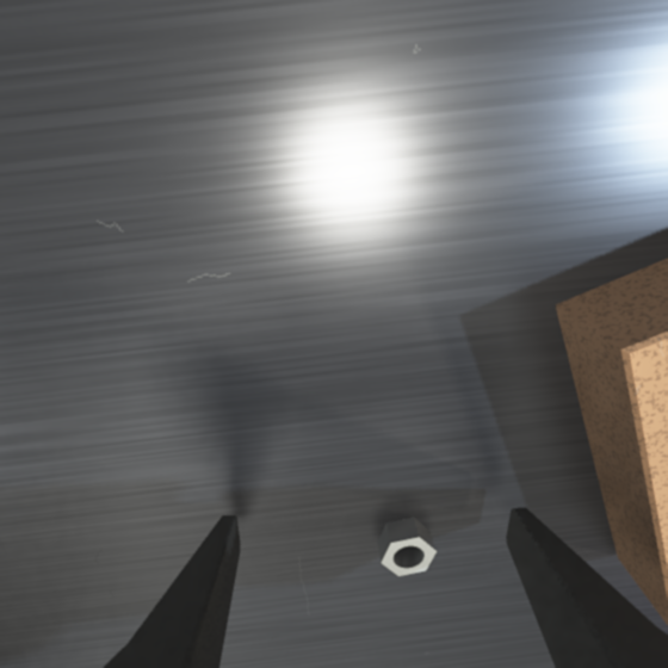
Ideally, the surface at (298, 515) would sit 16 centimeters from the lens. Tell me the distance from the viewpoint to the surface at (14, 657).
13.3 centimeters.
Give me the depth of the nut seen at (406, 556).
Depth: 12 centimeters.
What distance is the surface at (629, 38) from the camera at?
I'd estimate 7.6 centimeters.
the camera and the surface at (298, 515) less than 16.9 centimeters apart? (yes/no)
Yes.
